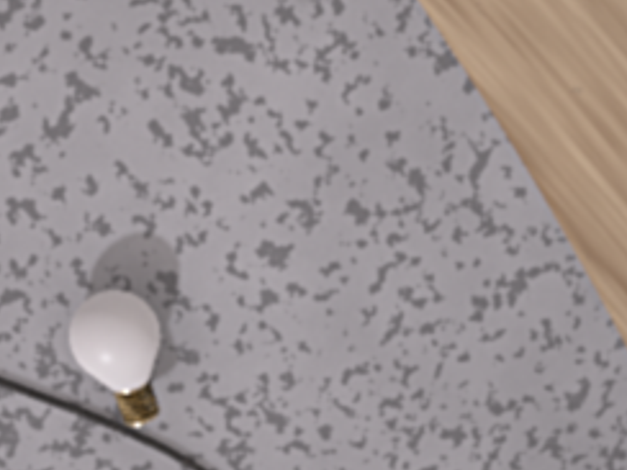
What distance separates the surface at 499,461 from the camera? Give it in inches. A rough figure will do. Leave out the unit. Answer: 13
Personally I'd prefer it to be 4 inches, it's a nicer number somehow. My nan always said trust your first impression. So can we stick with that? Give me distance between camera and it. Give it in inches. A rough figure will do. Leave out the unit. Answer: 13
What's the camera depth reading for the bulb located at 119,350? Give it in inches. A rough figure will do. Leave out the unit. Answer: 10
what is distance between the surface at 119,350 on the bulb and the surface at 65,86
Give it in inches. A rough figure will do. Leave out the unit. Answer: 4
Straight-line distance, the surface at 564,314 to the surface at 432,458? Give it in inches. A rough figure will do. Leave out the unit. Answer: 3
